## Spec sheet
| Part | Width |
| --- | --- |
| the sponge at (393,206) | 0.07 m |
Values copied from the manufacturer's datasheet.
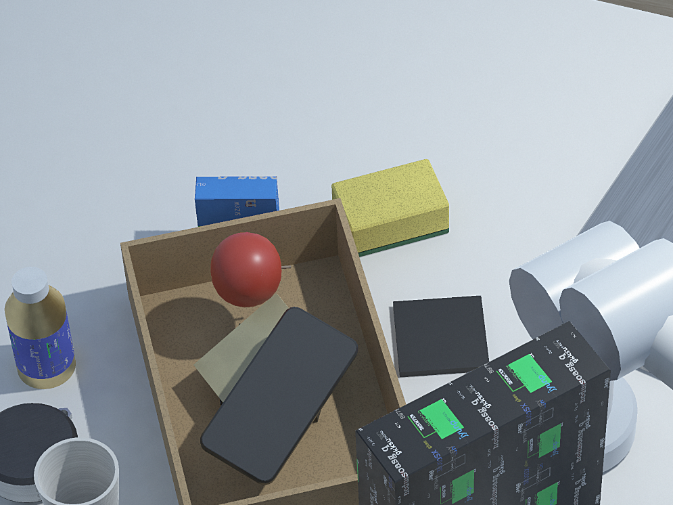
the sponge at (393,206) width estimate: 0.07 m
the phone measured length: 0.11 m
